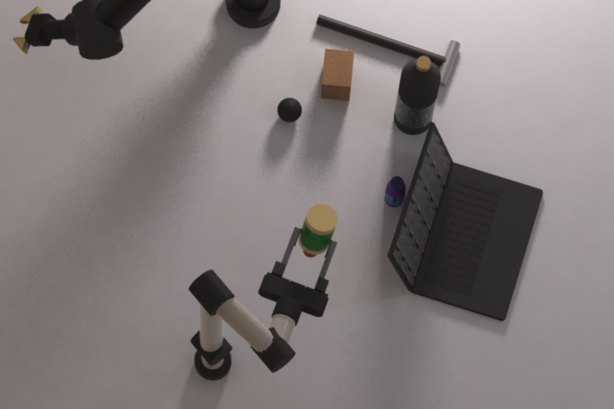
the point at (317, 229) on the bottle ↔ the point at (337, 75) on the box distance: 2 ft.
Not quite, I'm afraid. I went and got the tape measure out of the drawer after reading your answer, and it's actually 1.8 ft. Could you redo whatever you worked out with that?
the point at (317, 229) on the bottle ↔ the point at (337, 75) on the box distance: 1.8 ft.
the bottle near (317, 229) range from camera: 11.3 ft.
